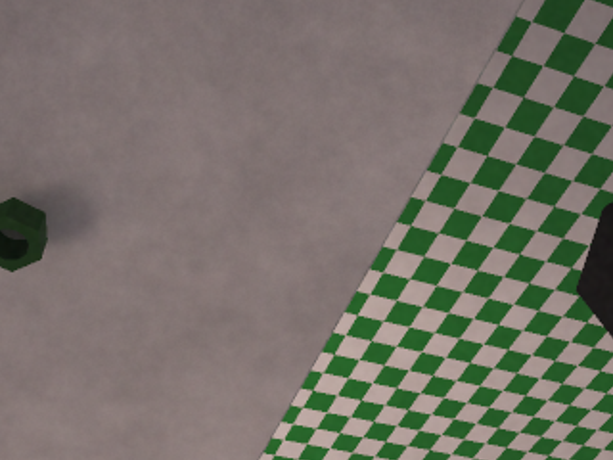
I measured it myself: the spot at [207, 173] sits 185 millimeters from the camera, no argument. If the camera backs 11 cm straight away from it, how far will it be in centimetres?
29.5 cm
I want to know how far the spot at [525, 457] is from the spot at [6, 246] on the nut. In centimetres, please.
144.2 cm
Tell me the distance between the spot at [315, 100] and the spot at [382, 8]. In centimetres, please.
3.1 cm
